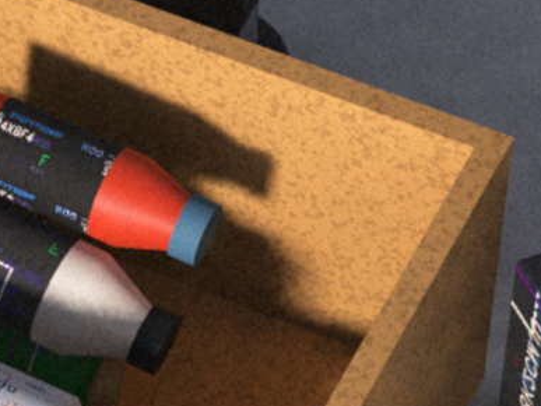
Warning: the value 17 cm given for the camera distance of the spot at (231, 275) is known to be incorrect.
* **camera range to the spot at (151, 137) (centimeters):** 213
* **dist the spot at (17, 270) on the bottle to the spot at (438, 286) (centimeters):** 19
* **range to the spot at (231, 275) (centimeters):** 218
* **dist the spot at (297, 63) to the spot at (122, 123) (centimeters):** 11
